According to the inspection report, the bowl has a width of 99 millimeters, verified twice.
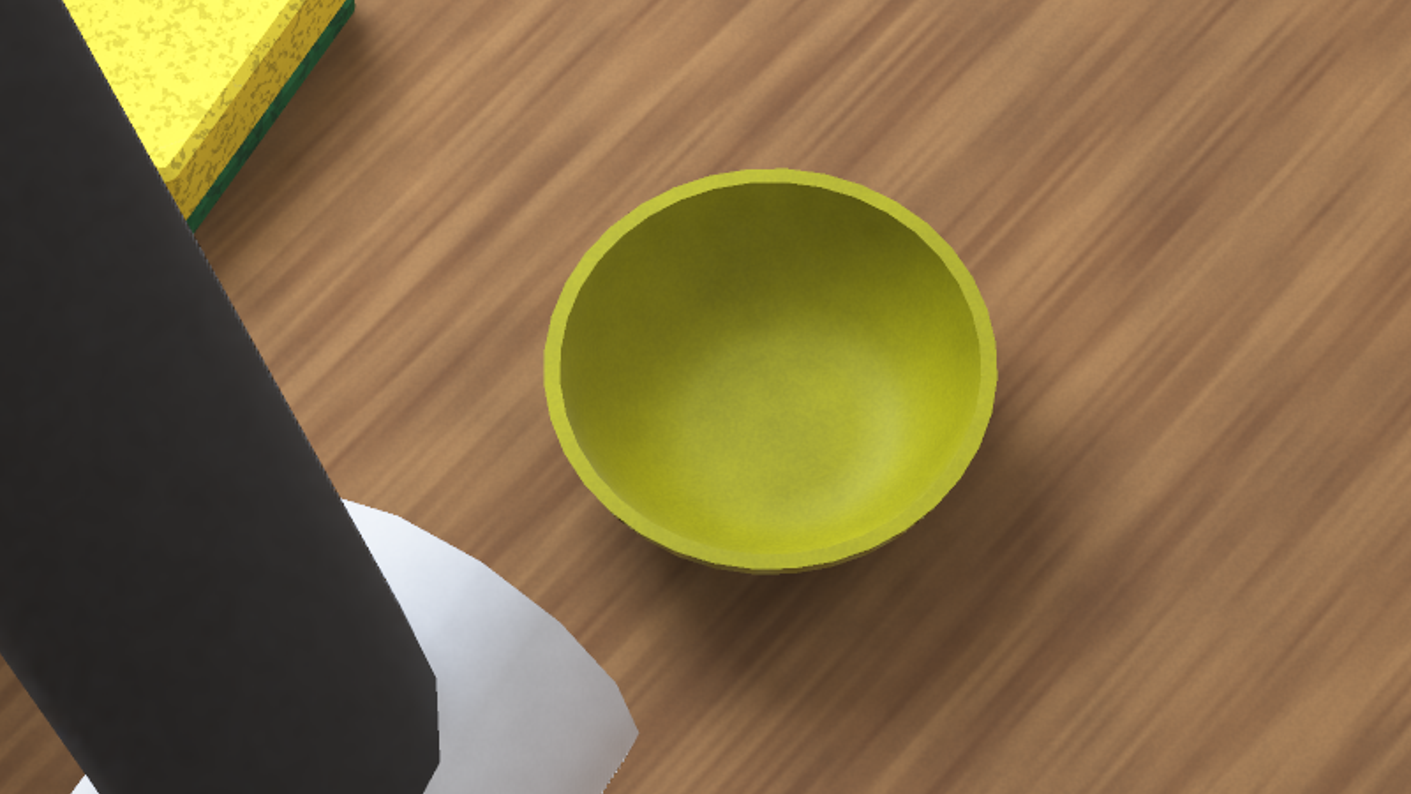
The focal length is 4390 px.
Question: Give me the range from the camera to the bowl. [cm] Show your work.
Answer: Actual size = 9.9 cm (your figure)
Endpoints: (545, 371), (995, 371)
Apparent size = 995 − 545 = 450 px
Depth = focal length × actual size / apparent size = 4390 × 9.9 / 450 = 96.6 cm
